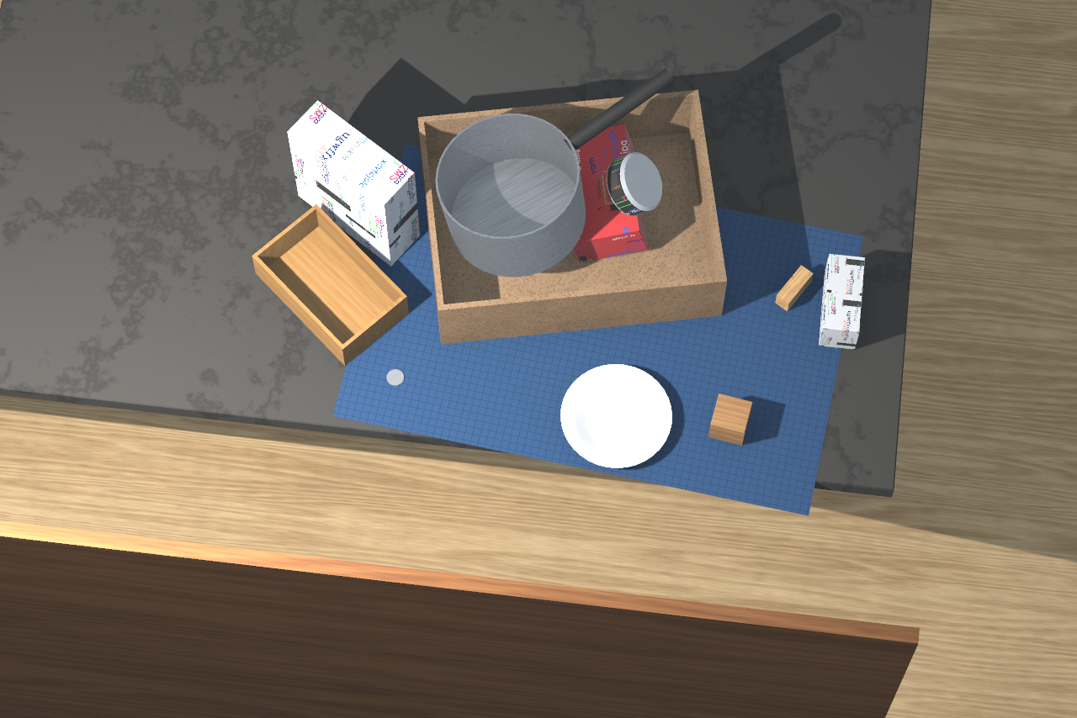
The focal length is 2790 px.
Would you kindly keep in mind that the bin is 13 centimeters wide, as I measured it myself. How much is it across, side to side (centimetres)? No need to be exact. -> 13 centimeters
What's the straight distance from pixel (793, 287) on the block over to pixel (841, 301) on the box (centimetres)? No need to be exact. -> 8 centimeters
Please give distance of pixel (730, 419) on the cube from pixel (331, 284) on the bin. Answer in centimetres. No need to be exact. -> 59 centimeters
